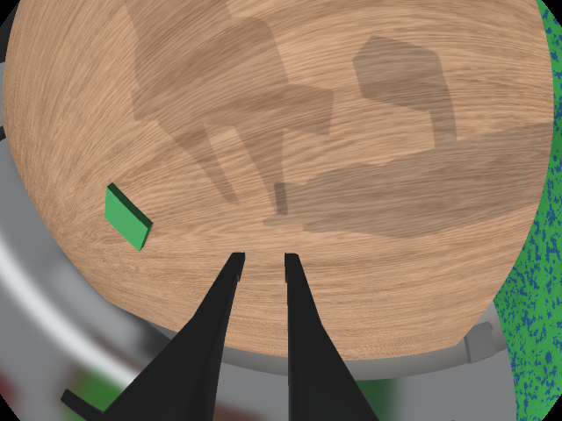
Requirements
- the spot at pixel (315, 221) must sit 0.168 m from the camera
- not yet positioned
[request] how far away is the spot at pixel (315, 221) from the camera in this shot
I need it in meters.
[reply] 0.134 m
